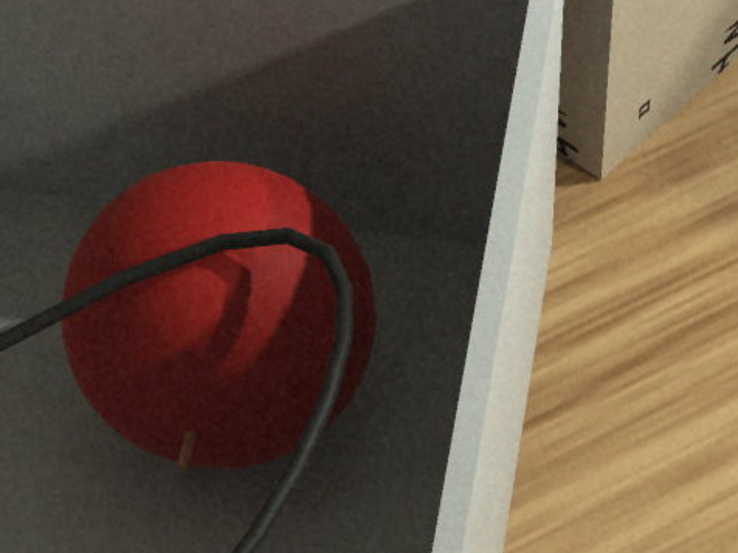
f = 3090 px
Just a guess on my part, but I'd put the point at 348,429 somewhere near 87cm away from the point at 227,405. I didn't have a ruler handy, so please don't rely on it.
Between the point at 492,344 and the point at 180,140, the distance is 17cm.
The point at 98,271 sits 74cm from the camera.
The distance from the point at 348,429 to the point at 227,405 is 6cm.
